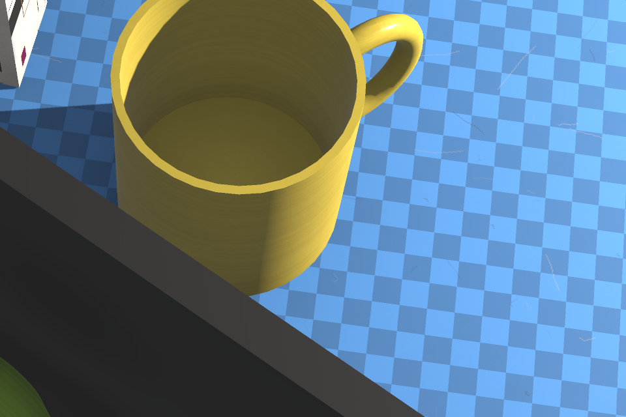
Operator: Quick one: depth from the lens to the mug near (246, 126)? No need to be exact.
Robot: The range from the camera to the mug near (246, 126) is 67 cm.
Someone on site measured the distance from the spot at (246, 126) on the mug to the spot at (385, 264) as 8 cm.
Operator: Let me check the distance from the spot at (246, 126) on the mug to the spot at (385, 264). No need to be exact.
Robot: The direct distance between the spot at (246, 126) on the mug and the spot at (385, 264) works out to 8 cm.
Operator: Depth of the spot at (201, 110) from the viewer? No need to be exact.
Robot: Relative to the camera, the spot at (201, 110) sits at a depth of 69 cm.
